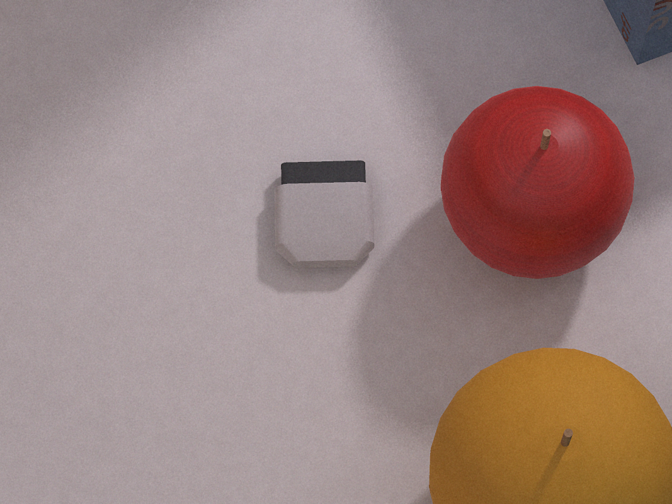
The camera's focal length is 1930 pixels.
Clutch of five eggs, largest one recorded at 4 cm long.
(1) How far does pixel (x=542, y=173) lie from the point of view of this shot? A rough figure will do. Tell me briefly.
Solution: Approximately 59 cm.
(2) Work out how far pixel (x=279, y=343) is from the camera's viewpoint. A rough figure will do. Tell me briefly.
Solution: 63 cm or so.
